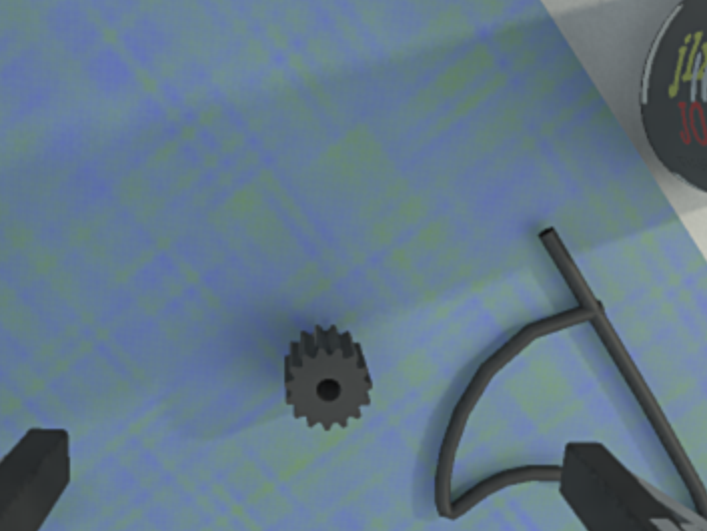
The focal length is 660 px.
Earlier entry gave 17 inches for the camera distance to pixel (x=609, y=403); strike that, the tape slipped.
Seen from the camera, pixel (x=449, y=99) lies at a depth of 6 inches.
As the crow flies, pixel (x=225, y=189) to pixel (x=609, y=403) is 5 inches.
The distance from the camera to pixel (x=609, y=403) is 7 inches.
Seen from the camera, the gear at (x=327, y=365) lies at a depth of 6 inches.
